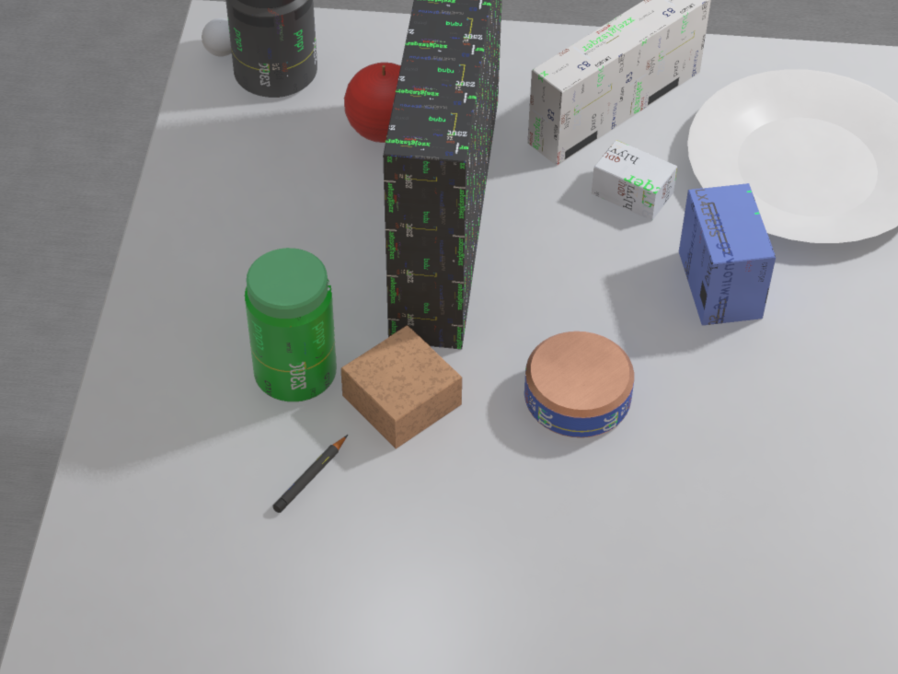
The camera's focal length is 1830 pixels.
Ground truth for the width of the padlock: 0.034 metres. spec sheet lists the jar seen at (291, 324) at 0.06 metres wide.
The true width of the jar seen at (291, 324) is 0.06 metres.
